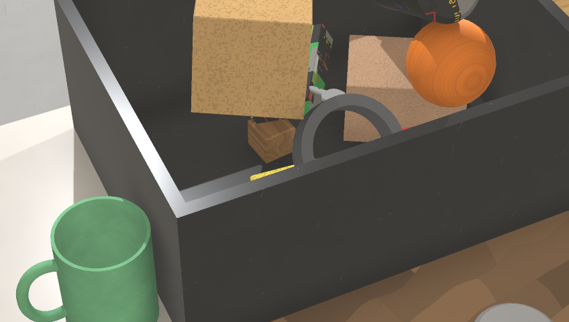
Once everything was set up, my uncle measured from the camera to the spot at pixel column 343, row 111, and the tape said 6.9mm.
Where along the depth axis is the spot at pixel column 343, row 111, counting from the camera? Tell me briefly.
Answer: It looks closer to 1245mm, so I'd double-check that 6.9mm.
